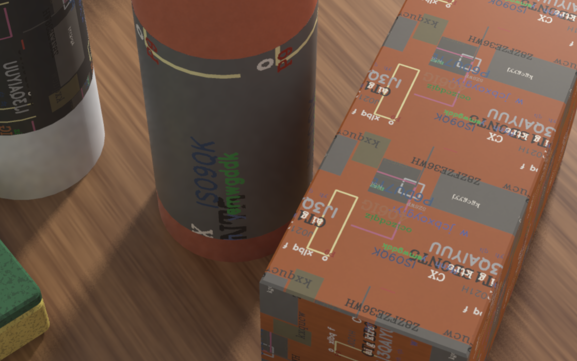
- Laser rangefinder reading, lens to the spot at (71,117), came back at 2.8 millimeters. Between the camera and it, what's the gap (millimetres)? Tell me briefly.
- About 482 millimeters, going by the photo. Is 2.8 millimeters a typo?
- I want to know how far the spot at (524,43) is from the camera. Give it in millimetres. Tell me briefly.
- 425 millimeters.
